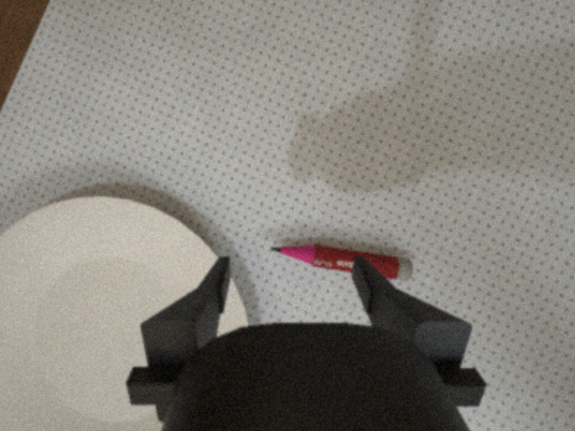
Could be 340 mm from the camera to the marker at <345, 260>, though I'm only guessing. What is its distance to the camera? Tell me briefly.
Maybe 249 mm.
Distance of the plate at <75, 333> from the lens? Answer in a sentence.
It's 273 mm away.
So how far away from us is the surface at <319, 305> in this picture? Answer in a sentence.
It's 272 mm away.
